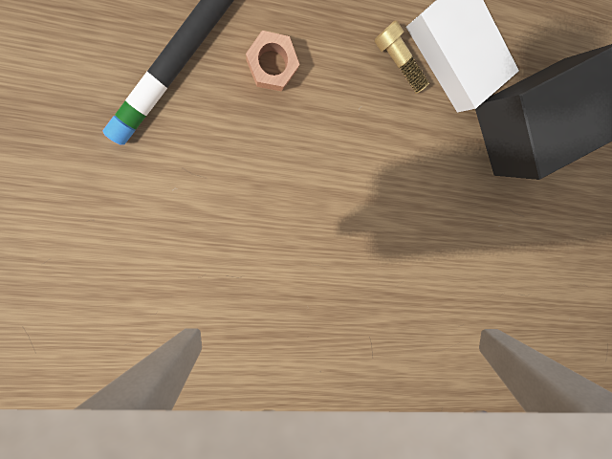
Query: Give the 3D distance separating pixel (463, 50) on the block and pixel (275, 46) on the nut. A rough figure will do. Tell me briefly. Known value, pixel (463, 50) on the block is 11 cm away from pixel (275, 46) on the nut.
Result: According to the information above, 11 cm.
